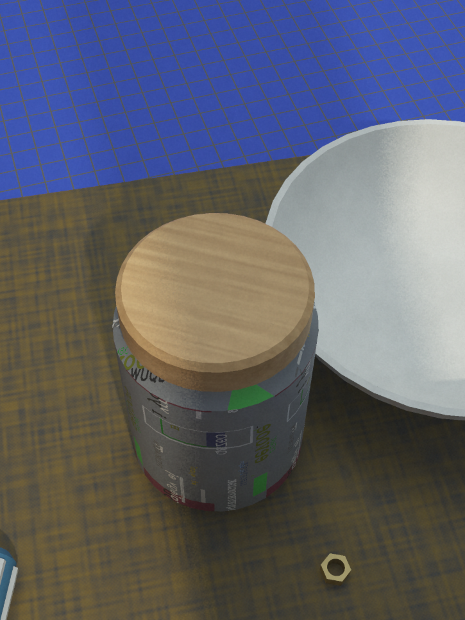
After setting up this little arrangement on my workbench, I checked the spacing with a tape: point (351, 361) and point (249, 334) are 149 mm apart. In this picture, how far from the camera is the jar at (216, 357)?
339 mm

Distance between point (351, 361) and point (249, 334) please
149 mm

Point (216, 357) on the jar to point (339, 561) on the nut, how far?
149 mm

